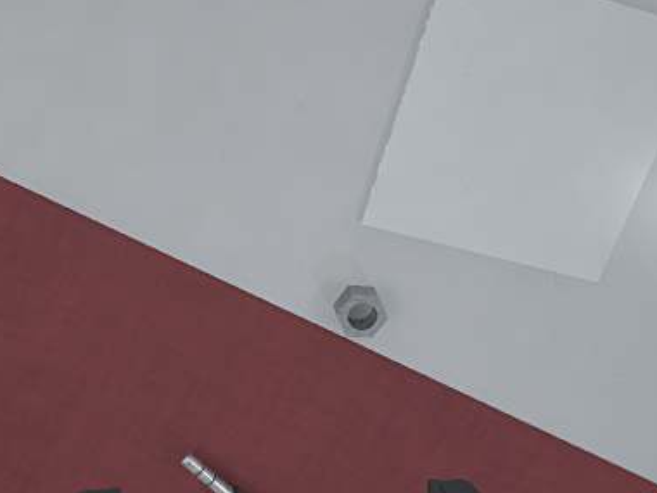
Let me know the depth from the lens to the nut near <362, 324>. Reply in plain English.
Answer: 292 mm.
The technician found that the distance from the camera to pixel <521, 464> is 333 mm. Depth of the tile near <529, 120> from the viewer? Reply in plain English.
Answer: Depth: 272 mm.
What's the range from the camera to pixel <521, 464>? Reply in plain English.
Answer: 333 mm, as you mentioned.
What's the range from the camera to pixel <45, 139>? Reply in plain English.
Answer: The depth is 251 mm.
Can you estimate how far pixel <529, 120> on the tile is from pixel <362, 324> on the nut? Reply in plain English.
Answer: I get 107 mm.
